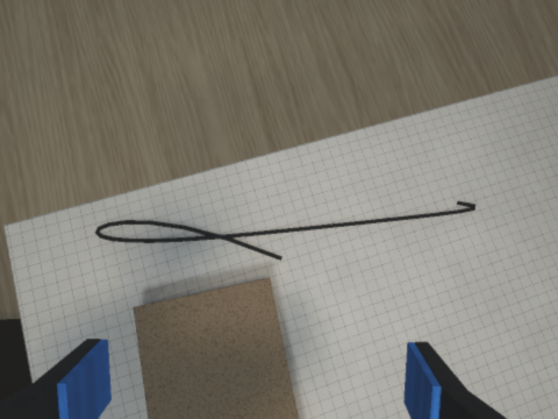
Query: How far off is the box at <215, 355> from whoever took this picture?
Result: about 0.362 metres
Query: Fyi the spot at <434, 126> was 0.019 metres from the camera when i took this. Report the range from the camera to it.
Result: About 0.451 metres, going by the photo. Is 0.019 metres a typo?
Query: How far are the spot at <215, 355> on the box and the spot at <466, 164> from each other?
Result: about 0.32 metres
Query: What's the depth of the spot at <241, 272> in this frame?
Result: about 0.407 metres
